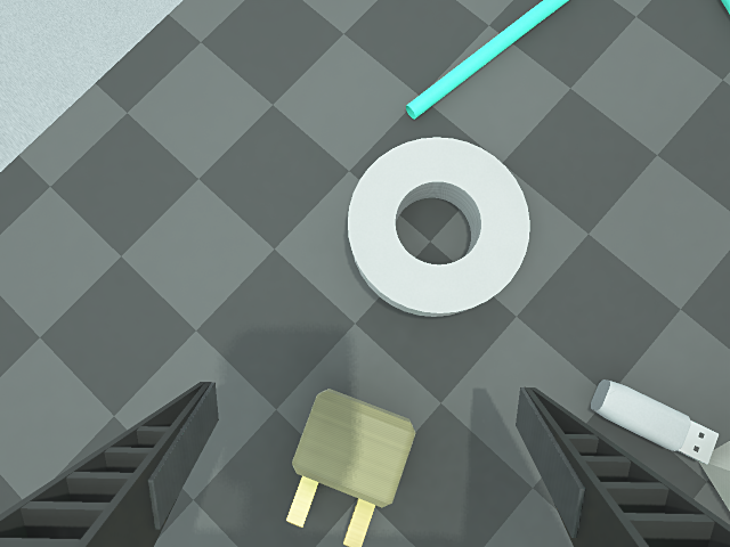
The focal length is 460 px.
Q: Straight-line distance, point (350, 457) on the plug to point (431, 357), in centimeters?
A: 4.9
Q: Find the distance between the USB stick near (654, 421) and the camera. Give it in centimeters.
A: 16.5
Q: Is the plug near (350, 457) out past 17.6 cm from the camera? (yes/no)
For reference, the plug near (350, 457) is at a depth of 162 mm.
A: No.
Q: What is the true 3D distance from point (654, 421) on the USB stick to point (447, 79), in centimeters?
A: 15.4
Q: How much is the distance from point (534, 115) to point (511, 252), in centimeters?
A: 6.9
